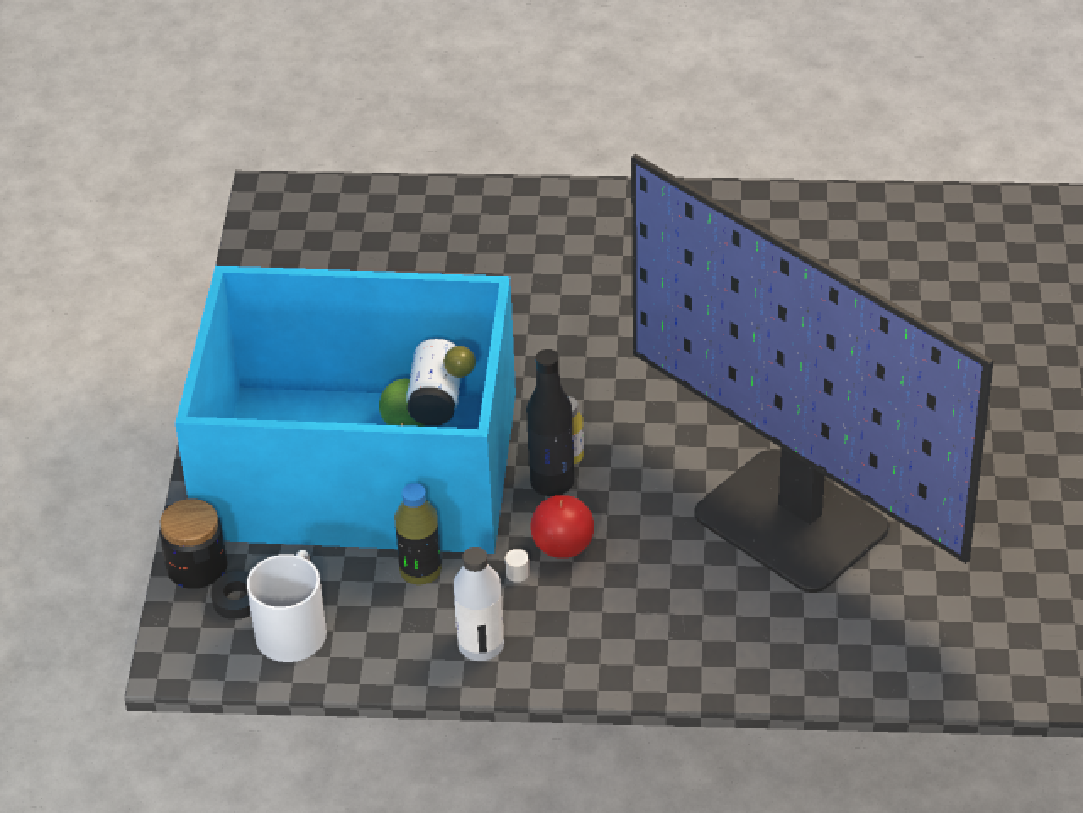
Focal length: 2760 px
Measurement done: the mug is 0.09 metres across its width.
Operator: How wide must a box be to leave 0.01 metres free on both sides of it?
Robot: 0.11 metres
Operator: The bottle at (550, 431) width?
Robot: 0.06 metres
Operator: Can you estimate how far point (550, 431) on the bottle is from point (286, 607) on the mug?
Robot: 0.45 metres
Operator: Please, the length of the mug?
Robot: 0.14 metres
